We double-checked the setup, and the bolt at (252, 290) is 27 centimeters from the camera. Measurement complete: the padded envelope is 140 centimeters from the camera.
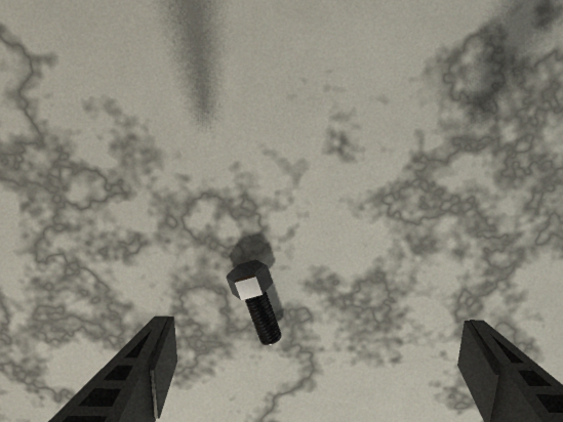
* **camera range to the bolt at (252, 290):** 27 centimeters
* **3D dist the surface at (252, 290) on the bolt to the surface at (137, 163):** 8.6 centimeters
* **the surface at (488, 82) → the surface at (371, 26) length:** 6.2 centimeters
